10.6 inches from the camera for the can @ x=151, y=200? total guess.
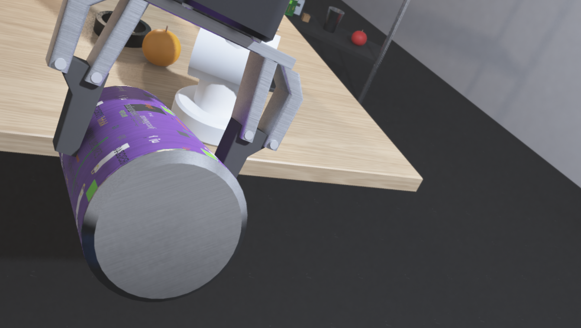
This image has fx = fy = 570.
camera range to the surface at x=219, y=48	29.5 inches.
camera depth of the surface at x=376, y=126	42.5 inches.
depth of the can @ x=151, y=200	8.5 inches.
